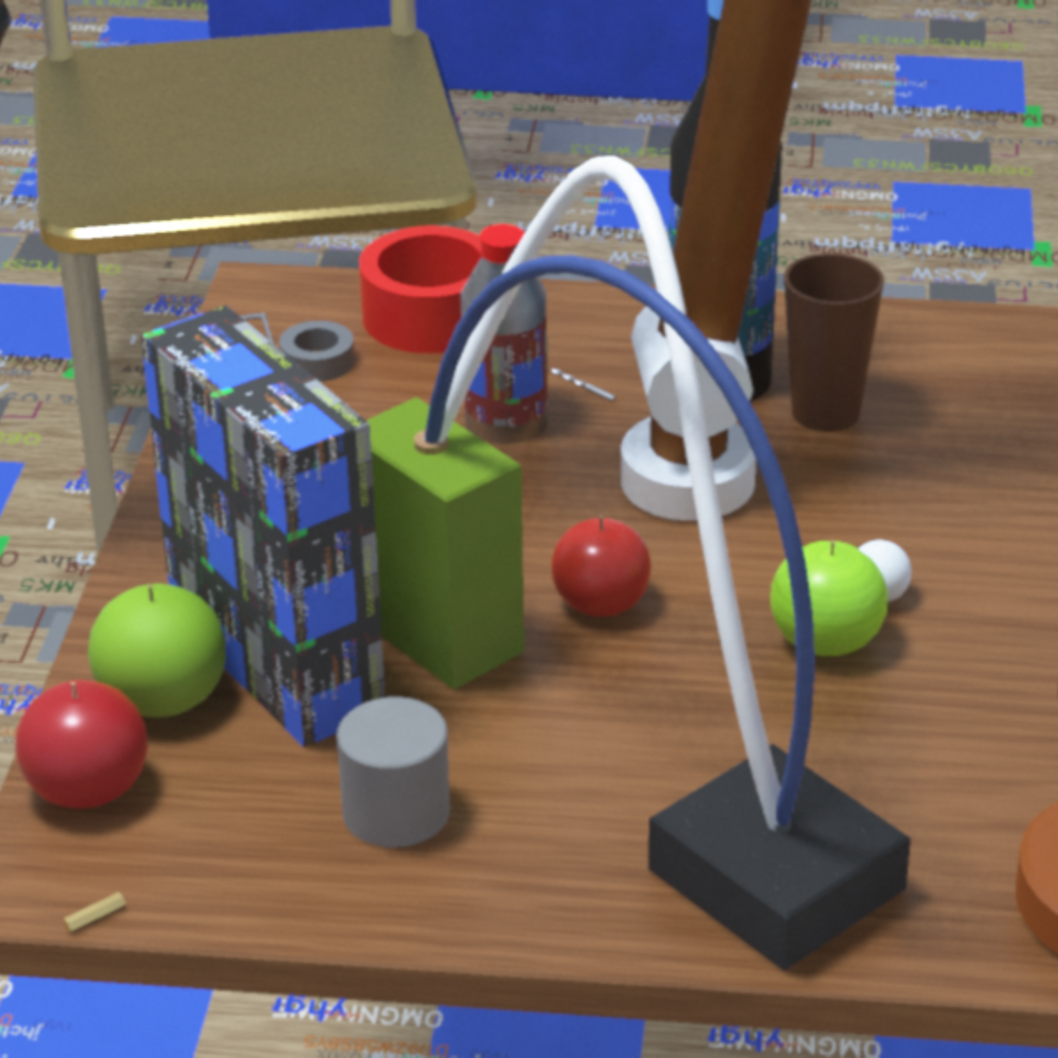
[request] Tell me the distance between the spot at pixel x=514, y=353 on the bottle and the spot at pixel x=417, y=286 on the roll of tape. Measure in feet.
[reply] 0.7 ft
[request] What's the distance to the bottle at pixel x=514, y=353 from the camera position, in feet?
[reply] 6.1 ft
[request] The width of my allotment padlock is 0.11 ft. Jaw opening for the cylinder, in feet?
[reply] 0.2 ft
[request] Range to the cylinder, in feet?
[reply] 5 ft
